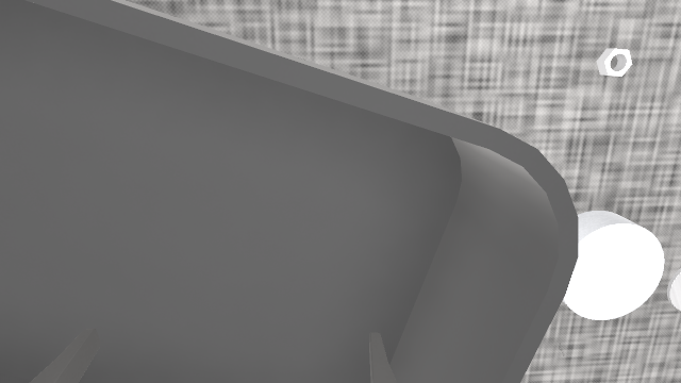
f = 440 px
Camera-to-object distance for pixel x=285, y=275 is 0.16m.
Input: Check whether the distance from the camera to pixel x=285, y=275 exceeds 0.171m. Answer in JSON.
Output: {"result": false}
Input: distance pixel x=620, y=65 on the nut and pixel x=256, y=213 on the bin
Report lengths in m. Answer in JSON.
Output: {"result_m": 0.131}
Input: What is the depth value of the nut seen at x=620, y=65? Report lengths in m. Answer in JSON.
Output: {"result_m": 0.147}
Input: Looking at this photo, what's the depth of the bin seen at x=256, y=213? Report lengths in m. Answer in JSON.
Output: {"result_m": 0.152}
